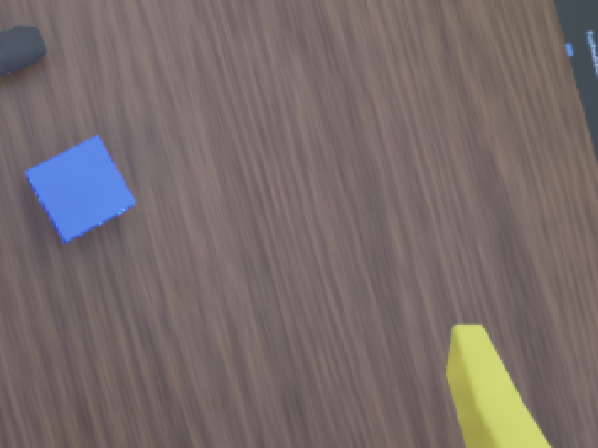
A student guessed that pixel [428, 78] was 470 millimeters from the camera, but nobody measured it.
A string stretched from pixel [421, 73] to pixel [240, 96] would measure 94 millimeters.
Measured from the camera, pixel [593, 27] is 1201 millimeters away.
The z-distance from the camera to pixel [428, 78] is 359 millimeters.
